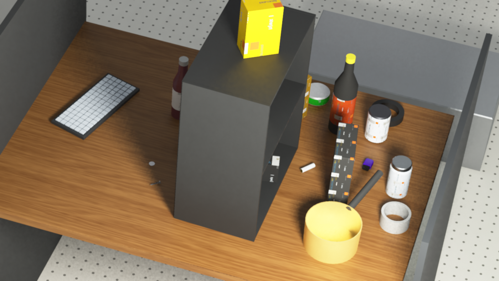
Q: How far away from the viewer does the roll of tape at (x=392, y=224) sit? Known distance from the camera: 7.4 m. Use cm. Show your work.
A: Distance from the camera ≈ 740.0 cm (as stated)
There's nothing to calculate: the depth is 740.0 cm.
